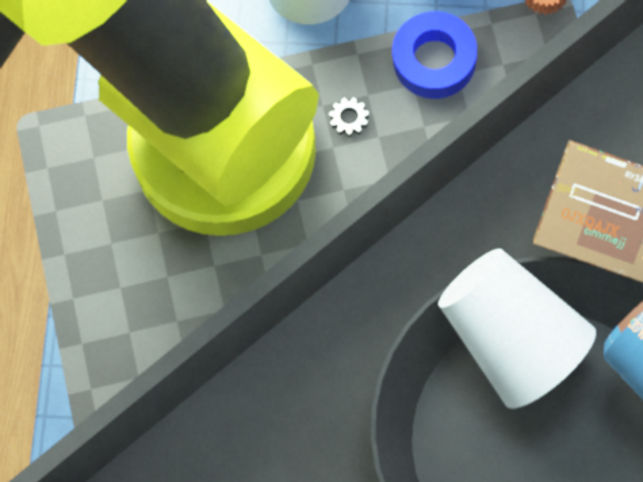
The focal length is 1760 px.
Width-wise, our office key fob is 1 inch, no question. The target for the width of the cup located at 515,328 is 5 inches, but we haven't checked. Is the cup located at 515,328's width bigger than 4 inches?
no

